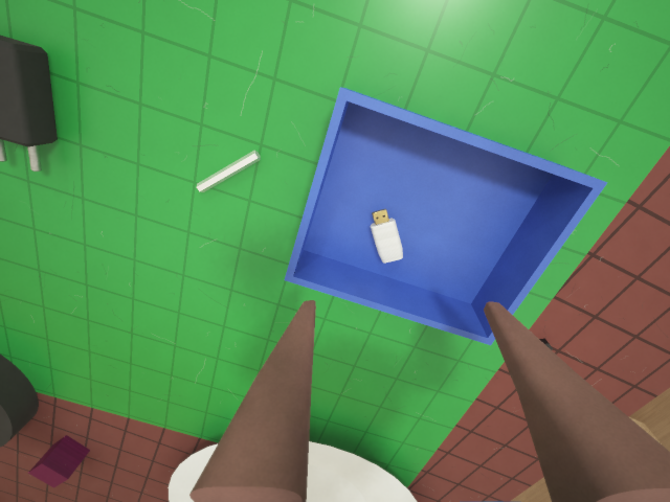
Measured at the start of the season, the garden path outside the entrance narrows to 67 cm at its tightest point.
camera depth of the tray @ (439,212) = 18 cm
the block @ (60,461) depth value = 29 cm
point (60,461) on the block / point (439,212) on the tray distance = 38 cm
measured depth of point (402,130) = 16 cm
